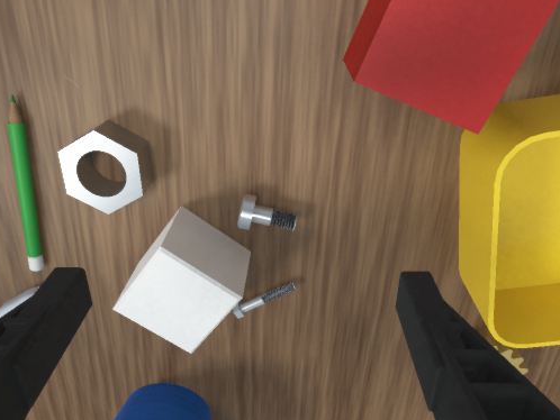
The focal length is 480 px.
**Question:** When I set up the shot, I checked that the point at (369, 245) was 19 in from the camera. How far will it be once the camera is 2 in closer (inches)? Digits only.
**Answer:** 17

